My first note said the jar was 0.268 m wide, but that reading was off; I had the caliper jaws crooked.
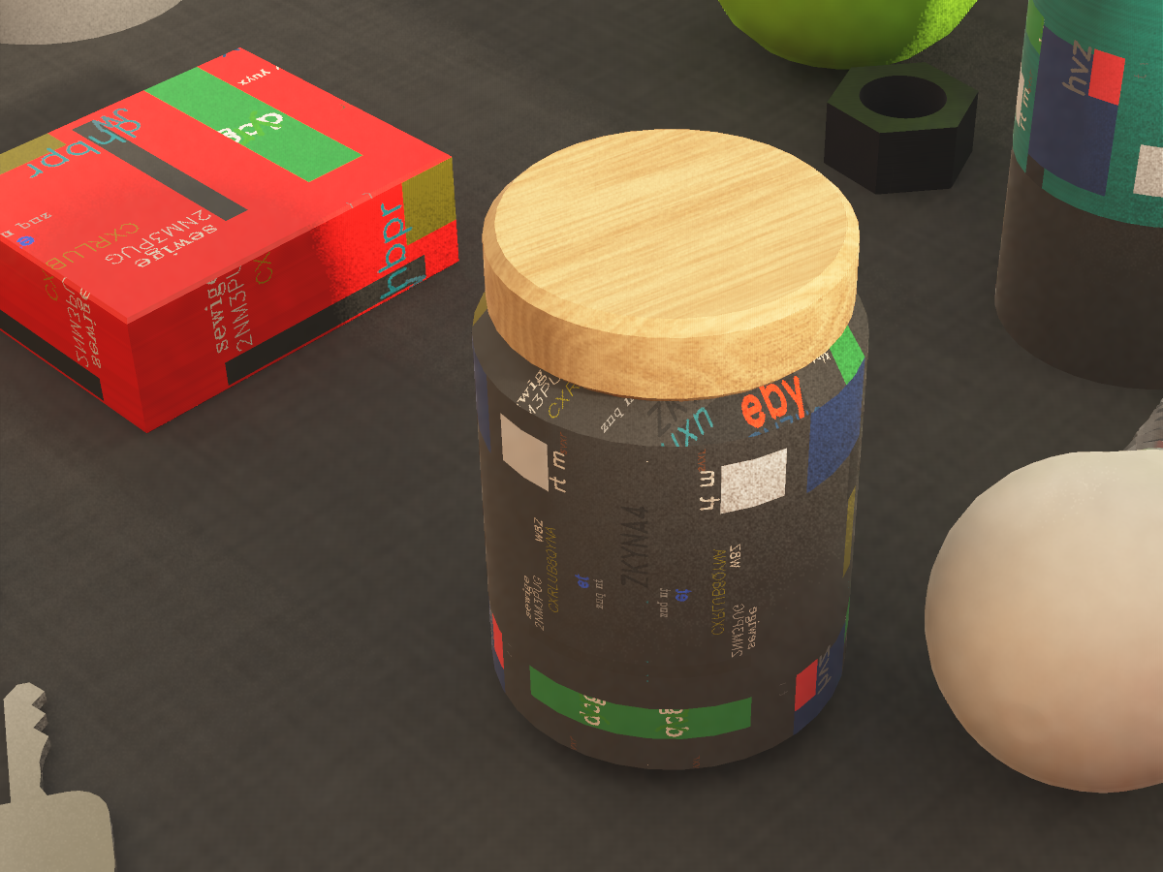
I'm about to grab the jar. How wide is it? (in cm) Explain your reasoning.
Depth ~ 35.0 cm
Edge pixels: (479, 449), (860, 449)
Span in pixels = 860 - 479 = 381 px
Focal length ~ 2180 px
True span = depth * span in pixels / focal length = 35.0 * 381 / 2180 = 6.1 cm
